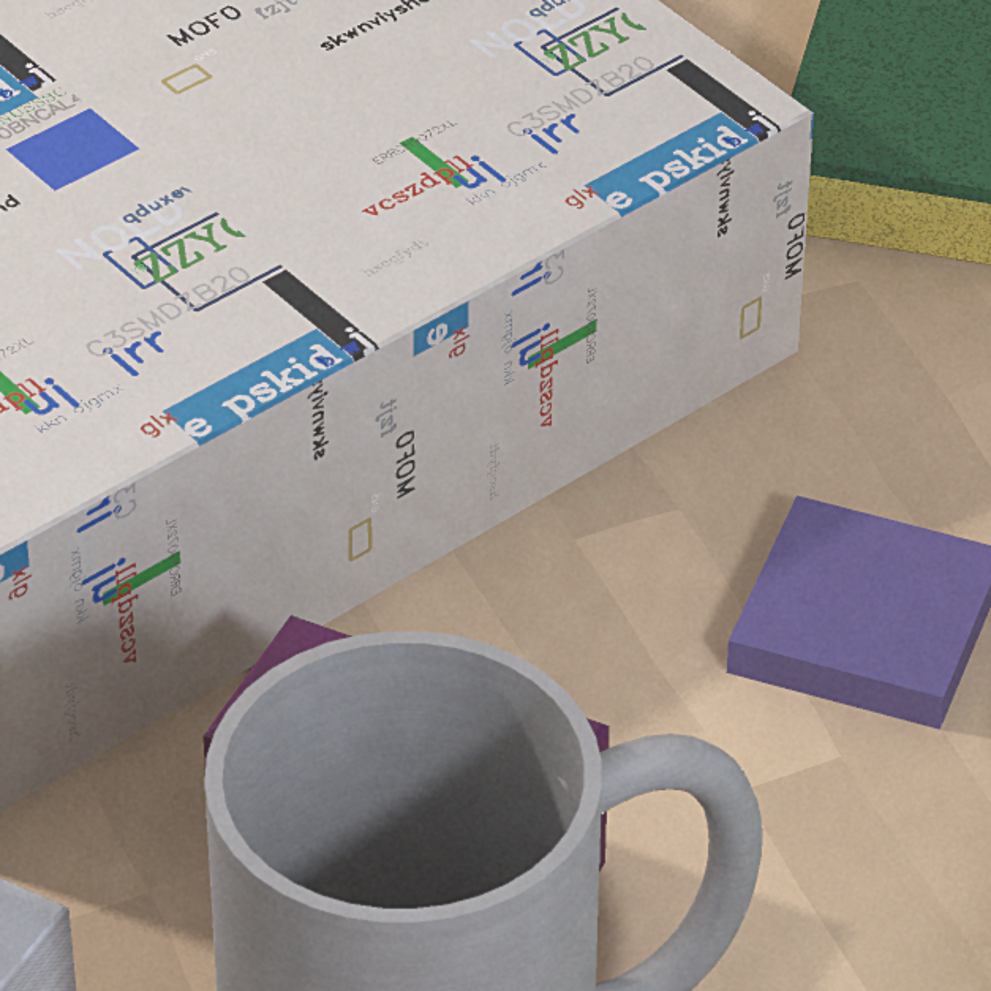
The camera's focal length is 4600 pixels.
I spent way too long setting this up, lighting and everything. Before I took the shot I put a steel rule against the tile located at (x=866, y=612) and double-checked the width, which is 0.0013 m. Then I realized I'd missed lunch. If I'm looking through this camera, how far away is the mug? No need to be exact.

Maybe 0.85 m.

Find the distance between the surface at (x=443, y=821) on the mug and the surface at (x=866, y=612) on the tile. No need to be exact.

Around 0.15 m.

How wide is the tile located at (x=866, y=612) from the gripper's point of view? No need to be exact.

It looks closer to 0.05 m, so I'd double-check that 0.0013 m.

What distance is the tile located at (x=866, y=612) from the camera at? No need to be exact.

0.96 m, roughly.

